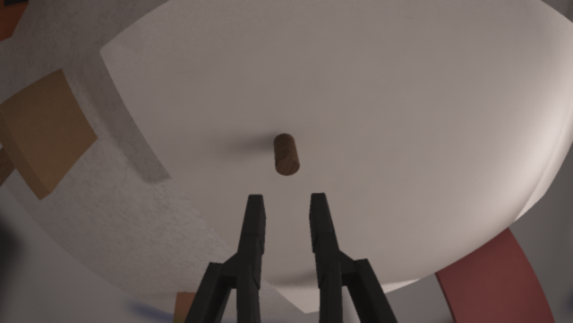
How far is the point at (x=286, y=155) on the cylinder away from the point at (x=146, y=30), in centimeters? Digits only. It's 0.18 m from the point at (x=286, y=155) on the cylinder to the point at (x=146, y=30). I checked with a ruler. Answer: 18
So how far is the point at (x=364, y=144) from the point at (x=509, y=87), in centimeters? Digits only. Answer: 30.5
